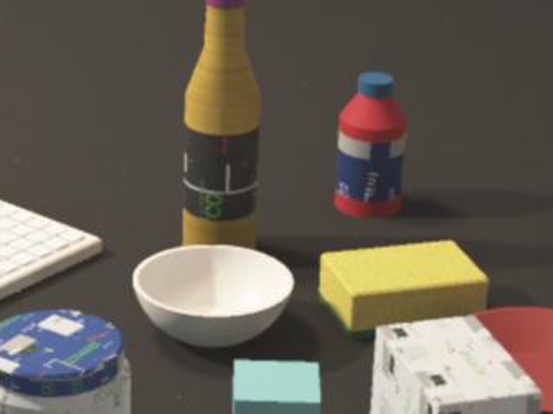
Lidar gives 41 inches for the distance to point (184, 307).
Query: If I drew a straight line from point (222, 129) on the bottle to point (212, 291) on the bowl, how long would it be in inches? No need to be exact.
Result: 4
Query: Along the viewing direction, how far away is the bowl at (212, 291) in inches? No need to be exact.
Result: 41
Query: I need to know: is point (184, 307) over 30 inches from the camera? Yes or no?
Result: yes
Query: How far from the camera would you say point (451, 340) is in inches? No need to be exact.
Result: 31
